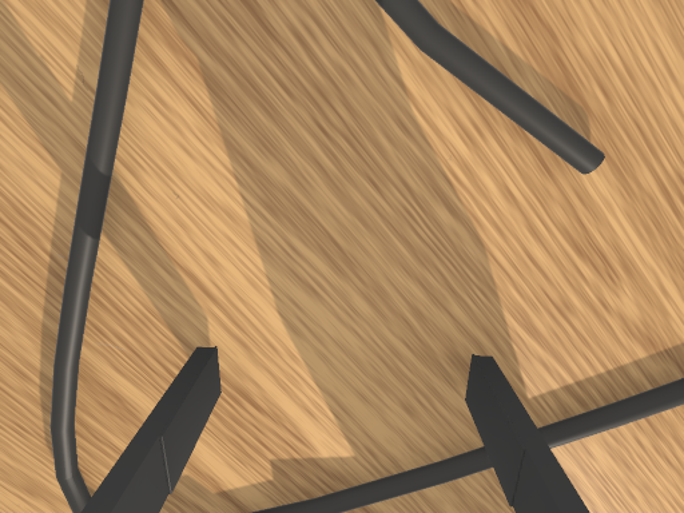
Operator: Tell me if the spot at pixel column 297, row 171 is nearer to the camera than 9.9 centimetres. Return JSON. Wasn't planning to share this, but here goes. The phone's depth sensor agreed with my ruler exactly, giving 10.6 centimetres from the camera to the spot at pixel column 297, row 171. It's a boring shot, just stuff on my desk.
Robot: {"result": false}
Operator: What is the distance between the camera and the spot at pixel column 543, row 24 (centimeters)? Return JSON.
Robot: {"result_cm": 9.3}
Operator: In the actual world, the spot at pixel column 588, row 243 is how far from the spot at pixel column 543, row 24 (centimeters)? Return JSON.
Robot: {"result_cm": 6}
